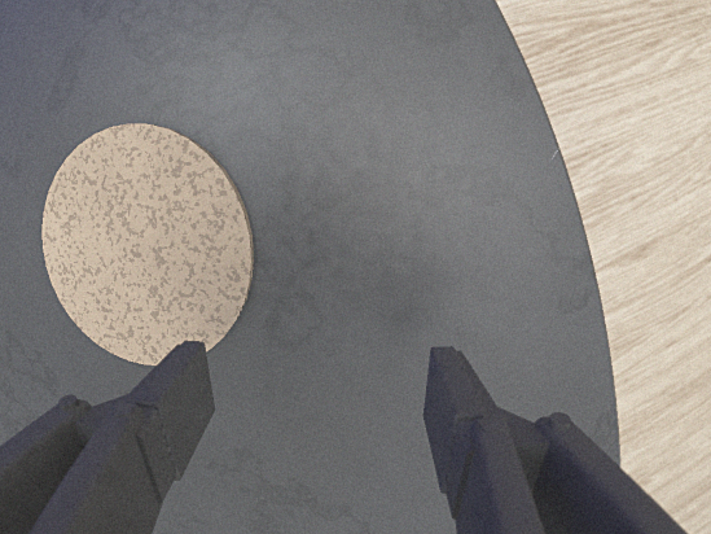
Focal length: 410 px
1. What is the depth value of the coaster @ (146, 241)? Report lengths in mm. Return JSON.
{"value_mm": 141}
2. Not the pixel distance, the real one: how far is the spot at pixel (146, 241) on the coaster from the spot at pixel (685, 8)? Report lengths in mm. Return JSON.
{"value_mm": 1387}
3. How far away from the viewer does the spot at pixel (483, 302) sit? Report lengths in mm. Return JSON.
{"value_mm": 150}
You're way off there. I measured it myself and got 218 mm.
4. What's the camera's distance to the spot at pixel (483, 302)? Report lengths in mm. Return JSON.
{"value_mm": 218}
